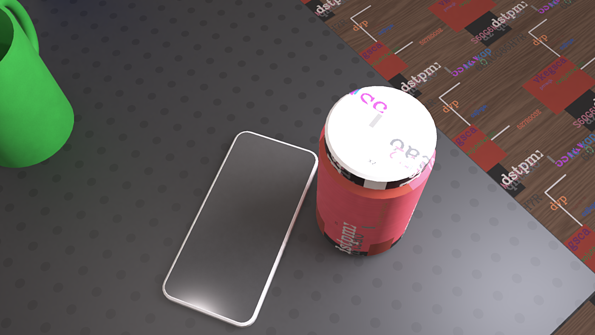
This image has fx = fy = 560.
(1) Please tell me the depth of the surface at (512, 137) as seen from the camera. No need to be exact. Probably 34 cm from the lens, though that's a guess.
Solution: about 127 cm
